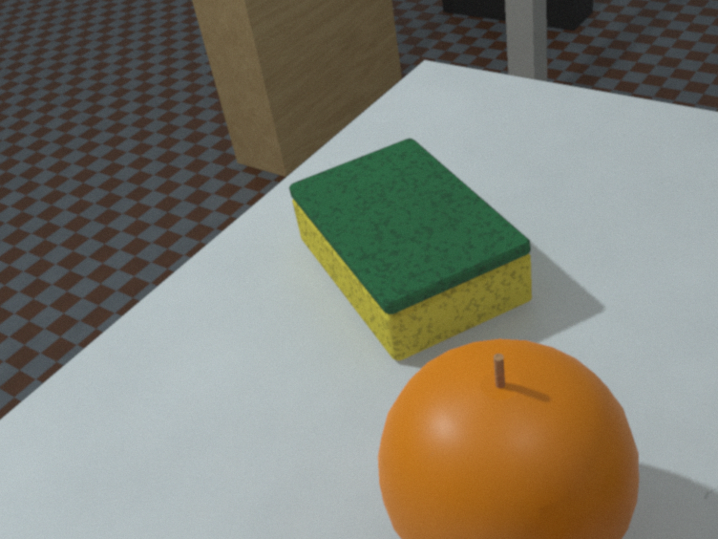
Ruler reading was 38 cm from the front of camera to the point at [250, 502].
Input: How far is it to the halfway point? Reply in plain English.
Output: It works out to 19 cm.
